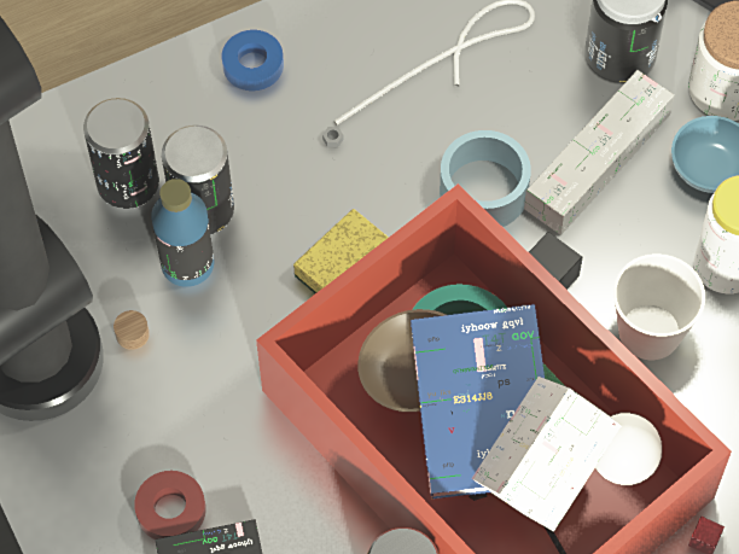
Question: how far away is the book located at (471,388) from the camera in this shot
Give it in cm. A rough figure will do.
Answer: 208 cm

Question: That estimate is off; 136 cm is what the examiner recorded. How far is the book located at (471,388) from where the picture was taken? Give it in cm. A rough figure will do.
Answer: 136 cm

